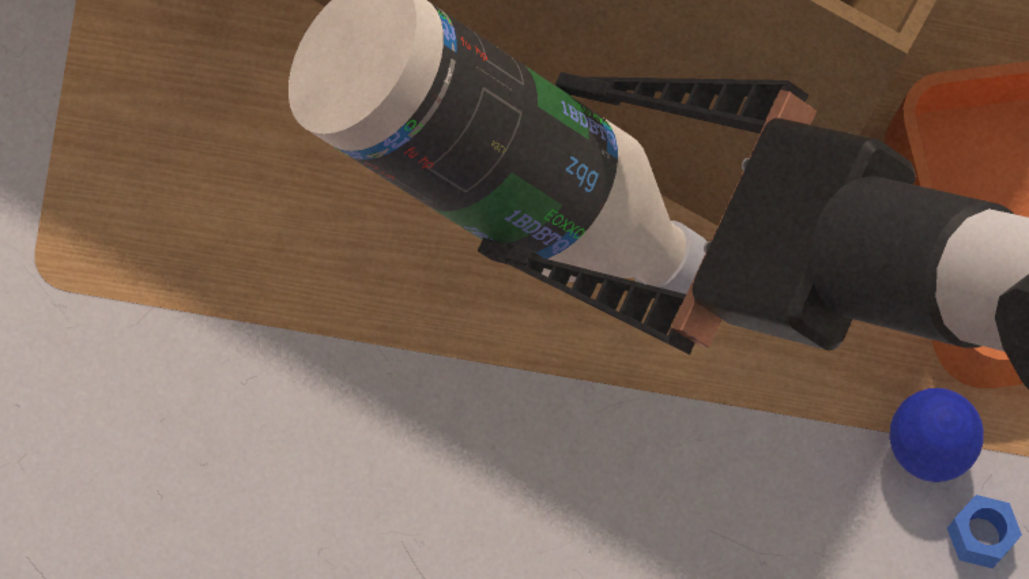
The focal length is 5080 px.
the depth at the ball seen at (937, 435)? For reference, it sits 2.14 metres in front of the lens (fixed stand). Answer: 2.14 metres
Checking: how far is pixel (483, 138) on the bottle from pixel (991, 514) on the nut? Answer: 0.37 metres
